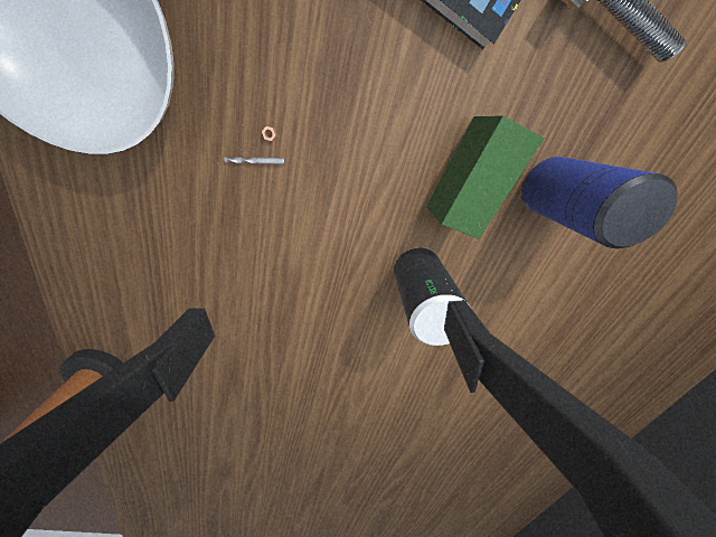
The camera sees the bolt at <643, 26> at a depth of 10 inches.
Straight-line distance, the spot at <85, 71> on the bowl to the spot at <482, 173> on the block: 16 inches.
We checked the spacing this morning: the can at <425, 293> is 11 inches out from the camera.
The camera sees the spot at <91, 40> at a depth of 10 inches.
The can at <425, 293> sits 11 inches from the camera.
